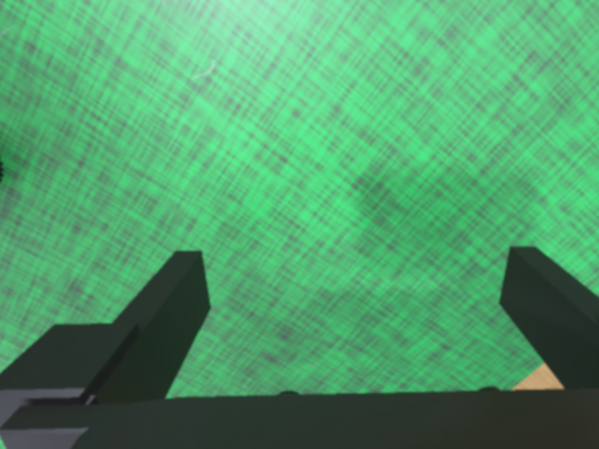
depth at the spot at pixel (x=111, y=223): 0.164 m.
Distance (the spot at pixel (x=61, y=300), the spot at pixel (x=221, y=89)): 0.125 m.
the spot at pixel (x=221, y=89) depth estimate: 0.139 m.
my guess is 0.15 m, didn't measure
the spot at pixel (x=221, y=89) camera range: 0.139 m.
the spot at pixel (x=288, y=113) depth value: 0.14 m.
